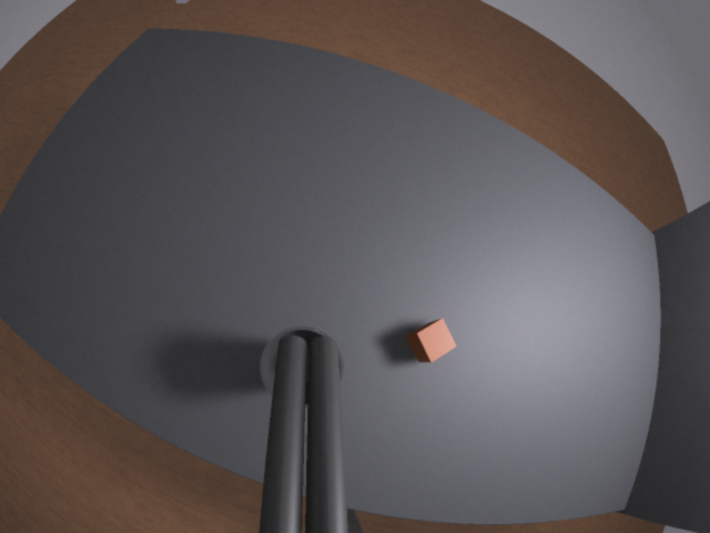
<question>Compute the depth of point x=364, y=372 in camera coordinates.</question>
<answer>Approx. 0.364 meters</answer>
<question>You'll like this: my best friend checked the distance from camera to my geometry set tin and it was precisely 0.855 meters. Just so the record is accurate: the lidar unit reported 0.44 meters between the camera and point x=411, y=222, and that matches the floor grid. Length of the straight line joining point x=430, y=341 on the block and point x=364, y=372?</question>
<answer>Approx. 0.089 meters</answer>
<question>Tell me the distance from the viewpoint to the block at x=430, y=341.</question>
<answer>Approx. 0.354 meters</answer>
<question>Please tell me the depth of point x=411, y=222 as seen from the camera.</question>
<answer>0.44 meters</answer>
